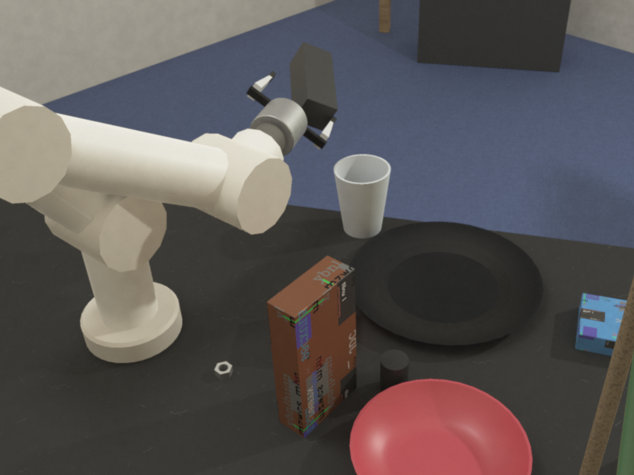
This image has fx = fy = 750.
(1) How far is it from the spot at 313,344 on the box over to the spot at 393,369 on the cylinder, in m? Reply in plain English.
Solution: Just about 0.12 m.
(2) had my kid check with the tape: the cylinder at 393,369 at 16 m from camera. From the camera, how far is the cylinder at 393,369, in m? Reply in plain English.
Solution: About 0.85 m, going by the photo. Is 16 m a typo?
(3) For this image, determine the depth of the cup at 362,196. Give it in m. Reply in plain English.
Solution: It's roughly 1.07 m from the lens.
